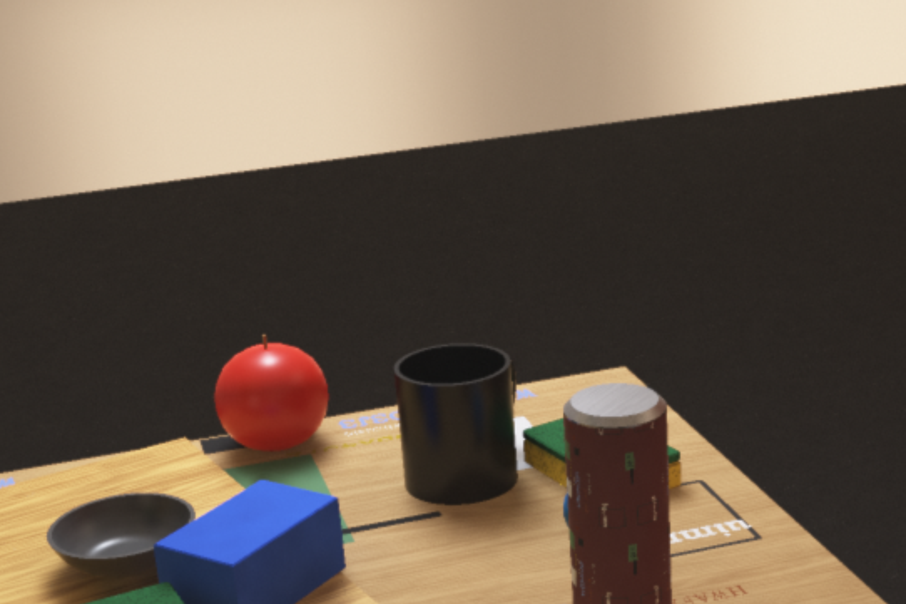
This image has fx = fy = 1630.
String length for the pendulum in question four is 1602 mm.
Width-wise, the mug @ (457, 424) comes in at 72 mm.
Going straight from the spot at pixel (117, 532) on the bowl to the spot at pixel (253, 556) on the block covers 161 mm.
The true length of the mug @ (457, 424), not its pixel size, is 110 mm.
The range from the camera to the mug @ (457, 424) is 1019 mm.
